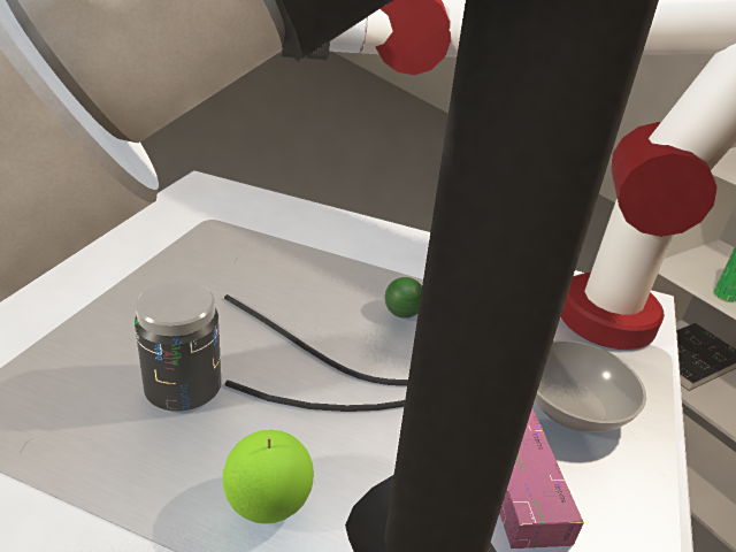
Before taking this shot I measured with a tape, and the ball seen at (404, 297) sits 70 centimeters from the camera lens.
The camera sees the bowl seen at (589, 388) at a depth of 65 centimeters.
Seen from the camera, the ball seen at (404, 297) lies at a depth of 70 centimeters.
